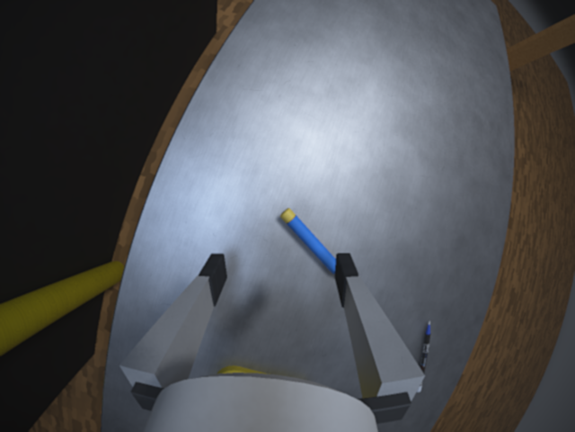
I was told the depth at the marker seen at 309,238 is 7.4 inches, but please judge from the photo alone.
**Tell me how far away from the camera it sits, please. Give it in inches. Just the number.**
9.8

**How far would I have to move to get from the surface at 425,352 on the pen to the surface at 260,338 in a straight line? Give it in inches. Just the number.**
9

